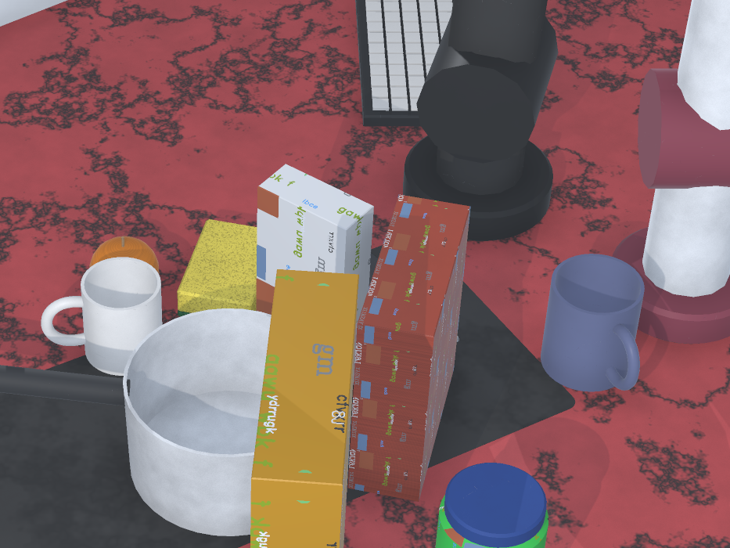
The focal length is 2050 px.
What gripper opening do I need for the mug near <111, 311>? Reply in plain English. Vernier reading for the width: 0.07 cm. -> About 0.07 m, going by the photo. Is 0.07 cm a typo?
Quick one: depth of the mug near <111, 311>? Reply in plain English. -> It's about 1.73 m away.
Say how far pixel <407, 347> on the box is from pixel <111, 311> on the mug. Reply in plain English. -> I get 0.29 m.
